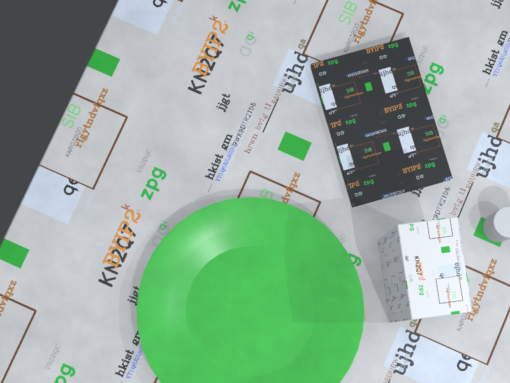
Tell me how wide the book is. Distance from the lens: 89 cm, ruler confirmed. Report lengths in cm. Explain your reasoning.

Distance from the camera ≈ 89.0 cm (given)
Endpoints: (331, 136), (430, 107)
Span in the image = √((430 - 331)² + (136 - 107)²) = 103 px
Focal length ≈ 1050 px
True span = distance from the camera · span in the image / focal length = 89.0 · 103 / 1050 = 8.7 cm
